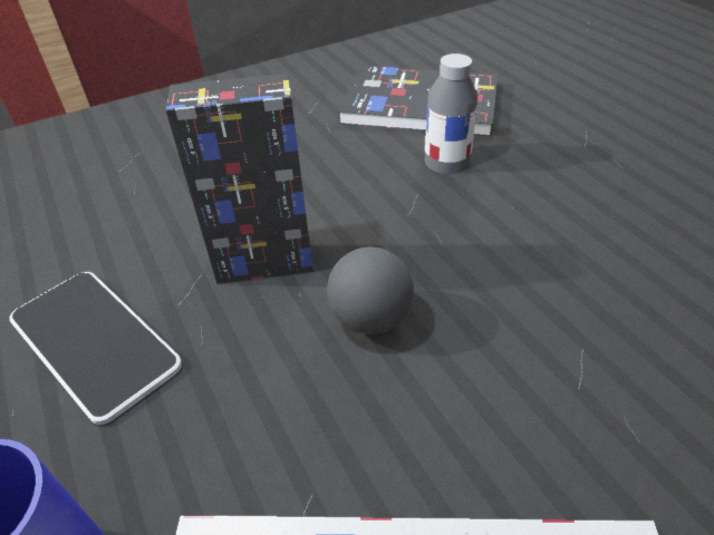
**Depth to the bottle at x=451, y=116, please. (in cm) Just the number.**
57.9

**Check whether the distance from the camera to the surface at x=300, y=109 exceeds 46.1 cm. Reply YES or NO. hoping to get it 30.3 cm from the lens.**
YES

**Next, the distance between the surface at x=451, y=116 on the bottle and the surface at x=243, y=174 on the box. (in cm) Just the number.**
24.1

